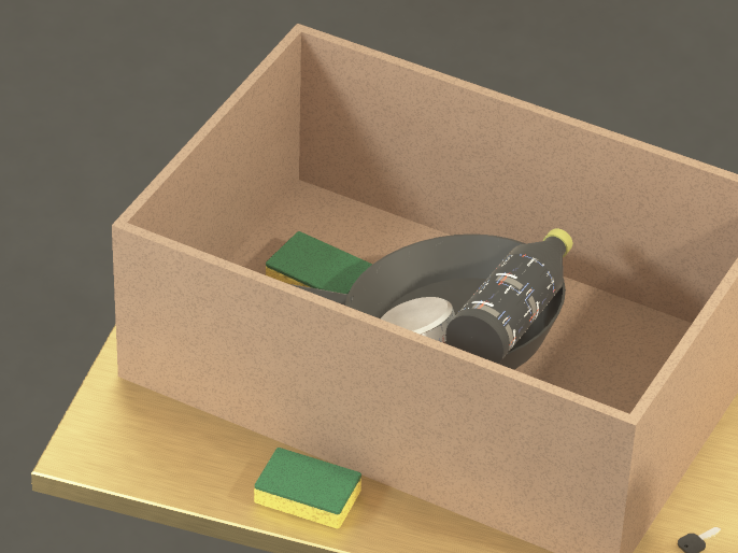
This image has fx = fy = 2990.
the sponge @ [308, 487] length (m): 0.1
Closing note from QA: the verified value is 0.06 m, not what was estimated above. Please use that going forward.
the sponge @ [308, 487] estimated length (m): 0.06
